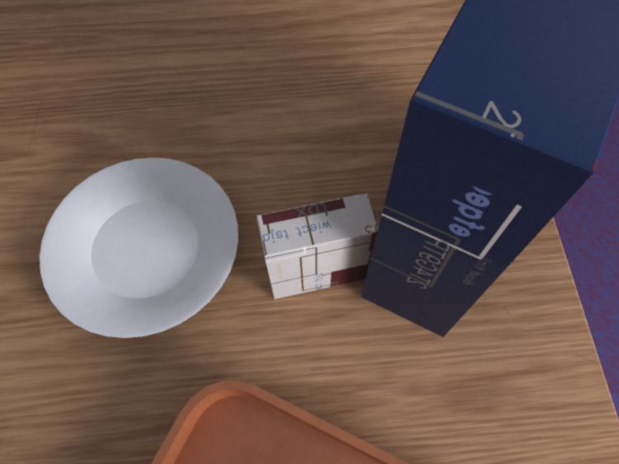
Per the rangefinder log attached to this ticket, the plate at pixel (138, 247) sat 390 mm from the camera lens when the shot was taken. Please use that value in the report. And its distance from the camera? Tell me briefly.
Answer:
Depth: 390 mm.
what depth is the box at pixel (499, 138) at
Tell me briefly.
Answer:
Depth: 173 mm.
